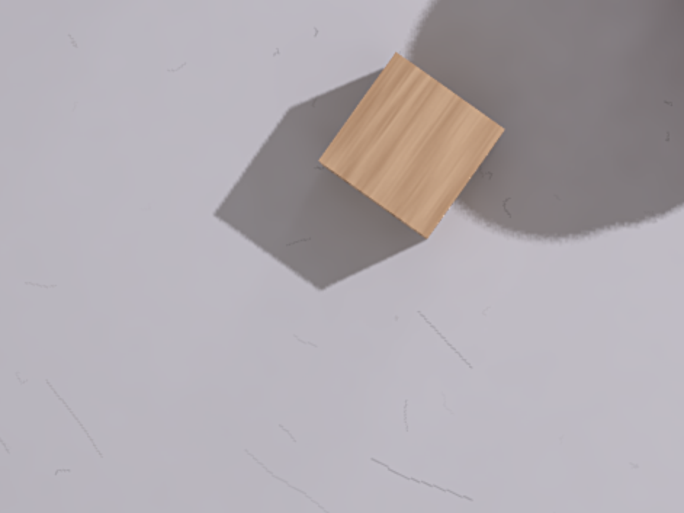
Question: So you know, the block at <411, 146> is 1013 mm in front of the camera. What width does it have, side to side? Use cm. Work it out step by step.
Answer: Distance from the camera ≈ 101.3 cm, as given
Edge pixels: (357, 107), (465, 184)
Span in pixels = sqrt((465 - 357)^2 + (184 - 107)^2) = 133 px
Focal length ≈ 2700 px
Actual span = distance from the camera * span in pixels / focal length = 101.3 * 133 / 2700 = 5.0 cm
